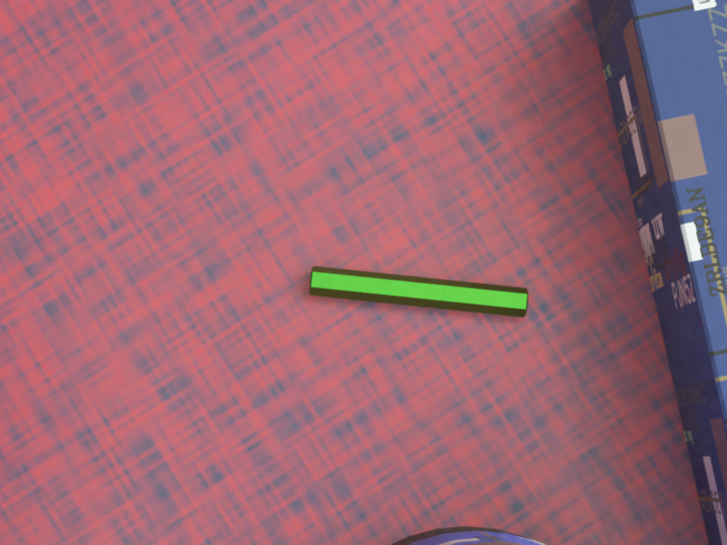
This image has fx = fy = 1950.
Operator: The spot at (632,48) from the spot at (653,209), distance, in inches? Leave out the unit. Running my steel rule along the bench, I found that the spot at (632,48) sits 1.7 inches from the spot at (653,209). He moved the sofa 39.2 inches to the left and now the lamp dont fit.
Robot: 1.7
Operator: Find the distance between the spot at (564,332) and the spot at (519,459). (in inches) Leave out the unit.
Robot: 1.4
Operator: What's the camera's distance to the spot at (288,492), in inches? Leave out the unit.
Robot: 20.5
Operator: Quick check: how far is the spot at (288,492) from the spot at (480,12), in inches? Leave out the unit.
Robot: 5.5
